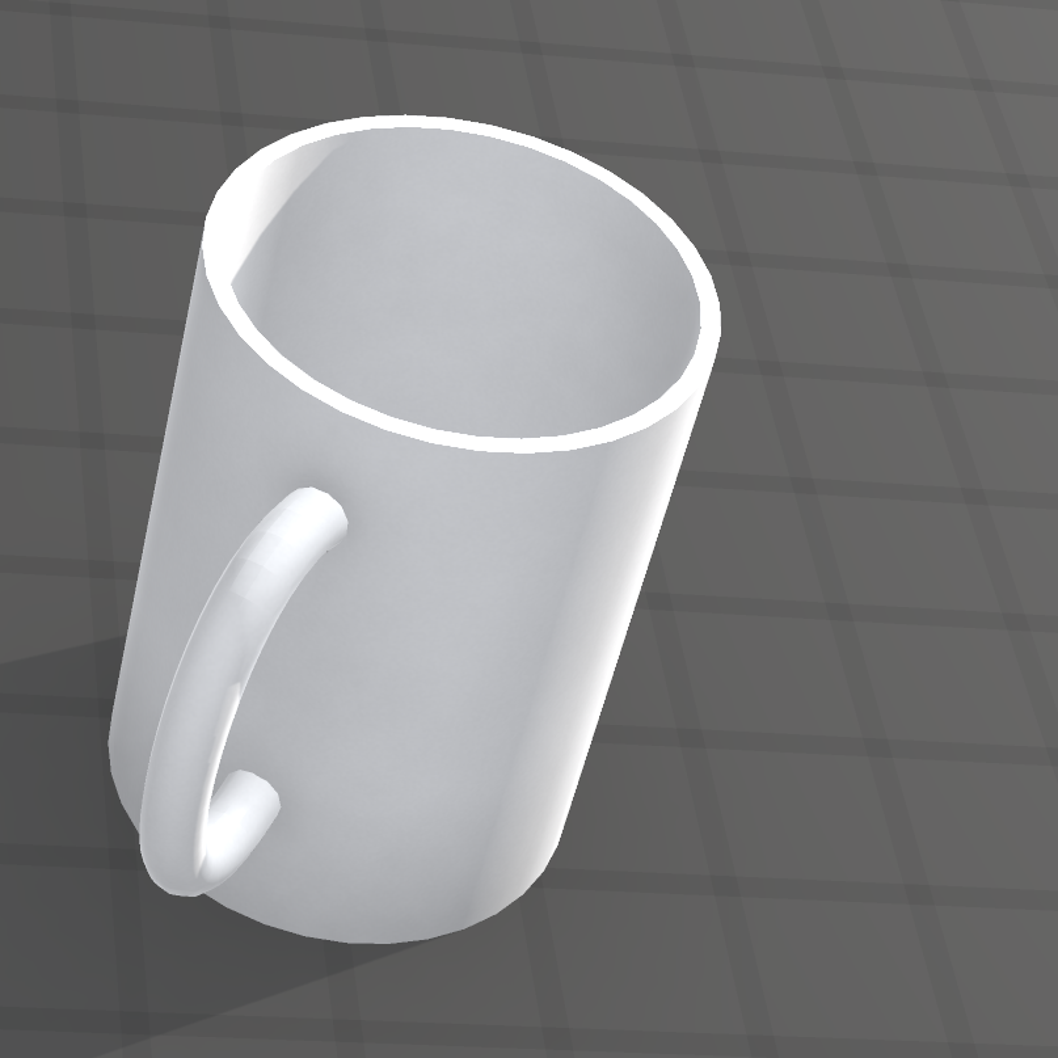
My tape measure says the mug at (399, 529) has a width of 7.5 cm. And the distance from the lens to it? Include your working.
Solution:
True size = 7.5 cm (your figure)
Opposite edges: (156, 485), (643, 577)
Size in the image = √((643 - 156)² + (577 - 485)²) = 496 px
Focal length ≈ 3580 px
Distance = focal length · true size / size in the image = 3580 · 7.5 / 496 = 54.1 cm
